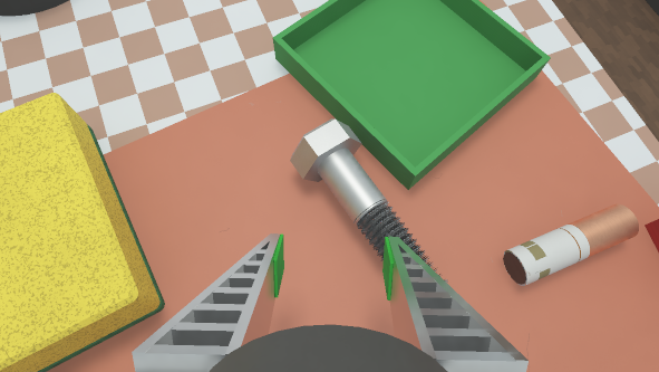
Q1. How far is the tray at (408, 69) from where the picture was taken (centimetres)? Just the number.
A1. 26.1

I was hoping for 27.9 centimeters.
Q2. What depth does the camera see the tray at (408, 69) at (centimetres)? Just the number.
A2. 26.1

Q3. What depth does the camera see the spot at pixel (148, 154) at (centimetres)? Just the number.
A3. 24.1

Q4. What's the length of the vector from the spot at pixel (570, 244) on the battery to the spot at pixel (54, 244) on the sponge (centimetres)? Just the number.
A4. 22.8

